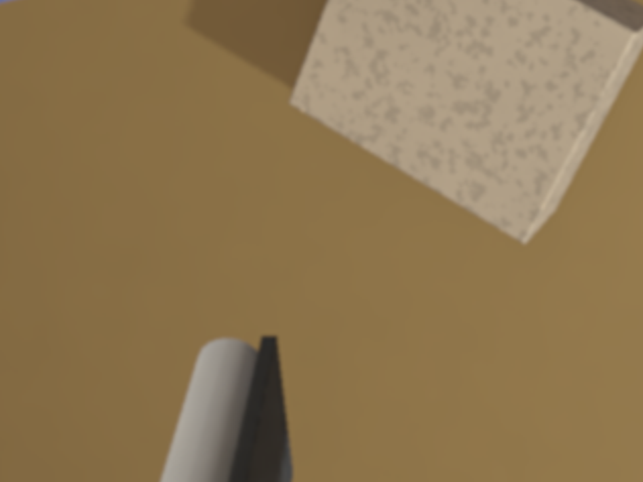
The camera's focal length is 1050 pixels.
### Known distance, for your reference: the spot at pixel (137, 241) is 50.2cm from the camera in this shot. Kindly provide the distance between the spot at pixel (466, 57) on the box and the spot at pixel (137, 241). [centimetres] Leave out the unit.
21.1

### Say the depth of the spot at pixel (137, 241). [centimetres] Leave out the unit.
50.2

